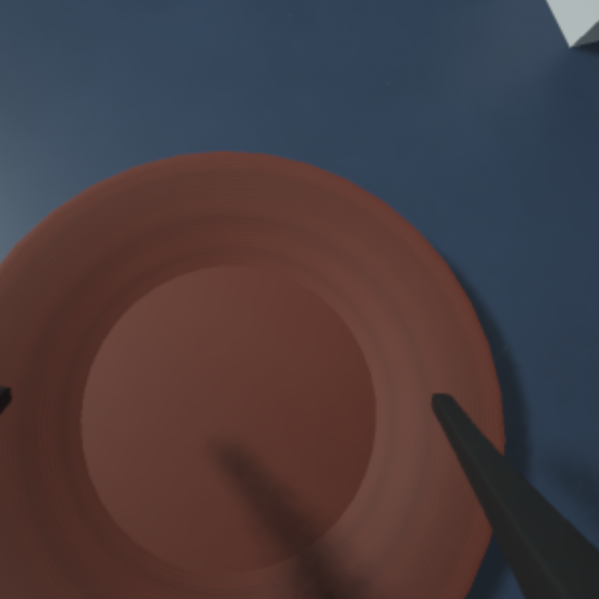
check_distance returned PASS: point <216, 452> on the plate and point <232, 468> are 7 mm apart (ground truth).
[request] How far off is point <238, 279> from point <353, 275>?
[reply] 39 mm
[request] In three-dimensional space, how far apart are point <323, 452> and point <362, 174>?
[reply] I get 100 mm.
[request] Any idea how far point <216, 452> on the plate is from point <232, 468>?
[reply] It comes to 7 mm.
